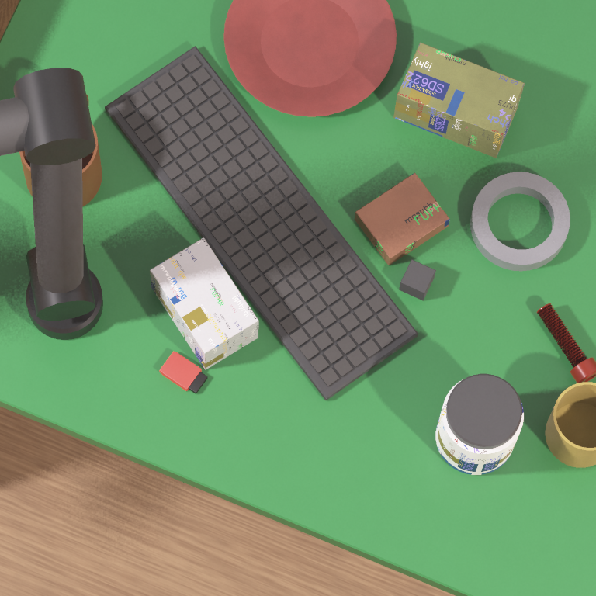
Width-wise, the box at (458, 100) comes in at 0.13 m.
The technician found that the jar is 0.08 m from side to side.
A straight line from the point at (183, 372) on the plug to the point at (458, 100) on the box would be 0.4 m long.
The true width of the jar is 0.08 m.
